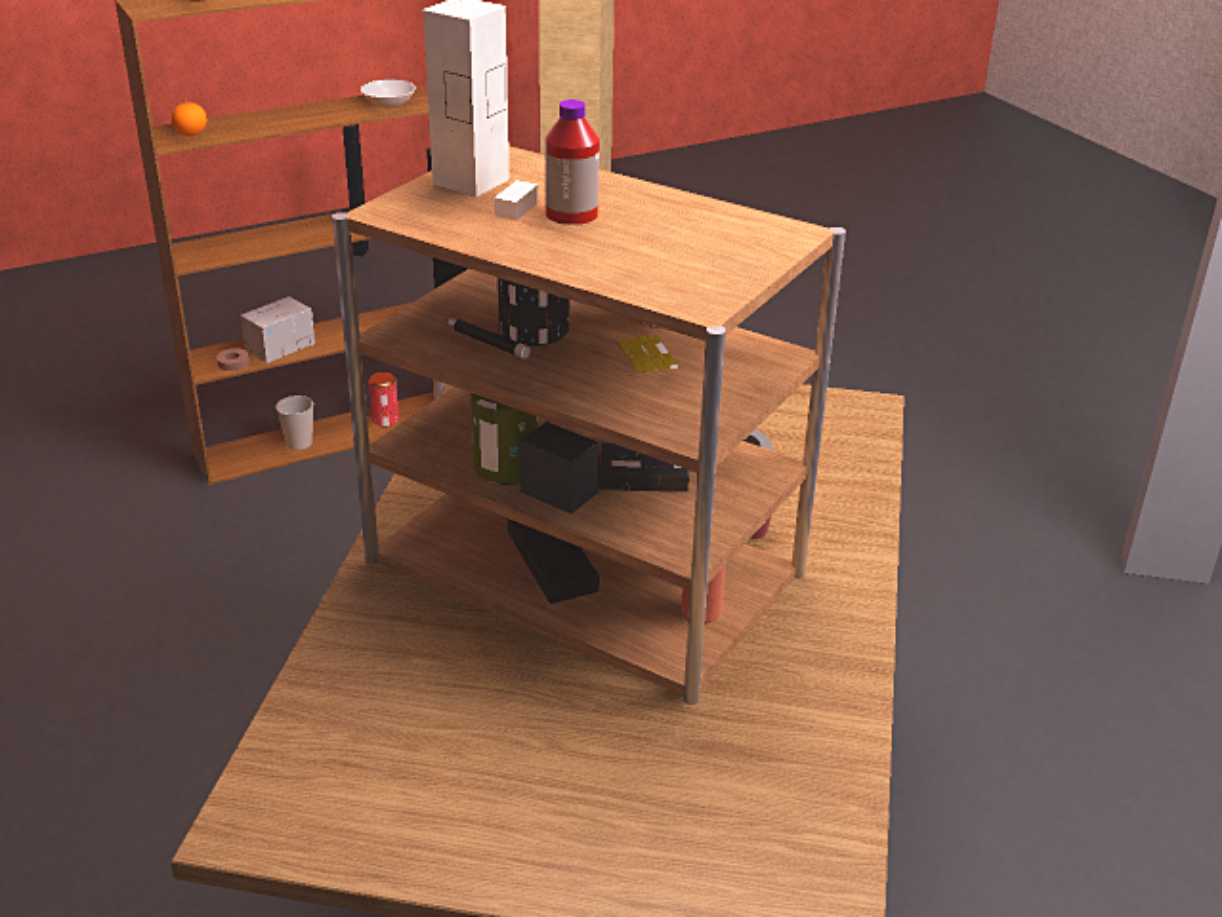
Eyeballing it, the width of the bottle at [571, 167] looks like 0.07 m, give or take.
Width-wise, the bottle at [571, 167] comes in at 0.06 m.
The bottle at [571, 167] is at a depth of 1.63 m.
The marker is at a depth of 1.75 m.
